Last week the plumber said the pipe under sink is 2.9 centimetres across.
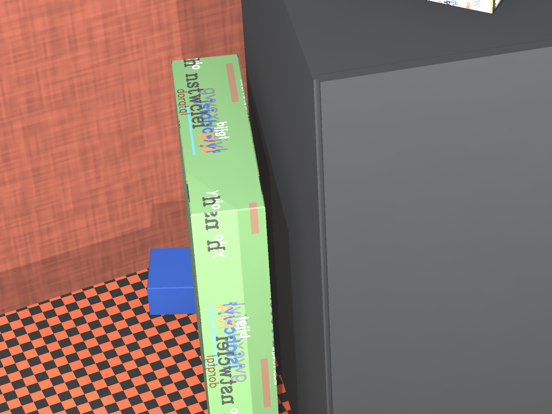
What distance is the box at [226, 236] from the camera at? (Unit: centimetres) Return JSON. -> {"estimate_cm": 131.7}
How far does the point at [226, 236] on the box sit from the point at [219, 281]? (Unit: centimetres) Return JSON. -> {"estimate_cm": 4.3}
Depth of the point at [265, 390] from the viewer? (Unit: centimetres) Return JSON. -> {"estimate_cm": 141.8}
